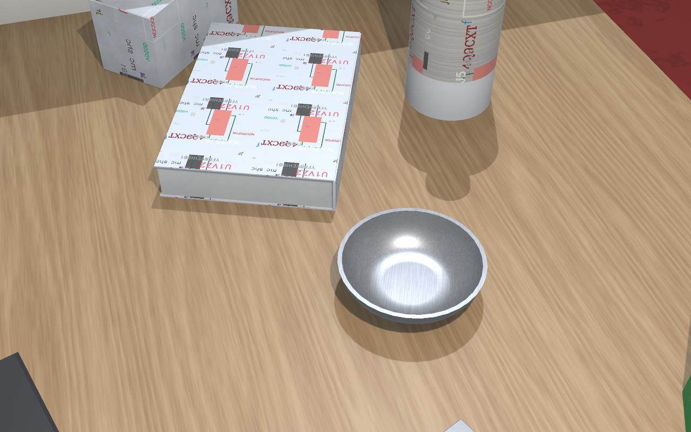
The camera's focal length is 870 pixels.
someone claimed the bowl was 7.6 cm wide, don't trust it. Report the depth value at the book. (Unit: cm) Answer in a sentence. I'd estimate 70.2 cm.
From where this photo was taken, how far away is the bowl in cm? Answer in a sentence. The bowl sits about 62.7 cm away.
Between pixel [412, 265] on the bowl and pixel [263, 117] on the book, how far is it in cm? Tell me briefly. Somewhere around 17.8 cm.
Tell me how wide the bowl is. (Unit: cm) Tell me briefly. roughly 10.2 cm
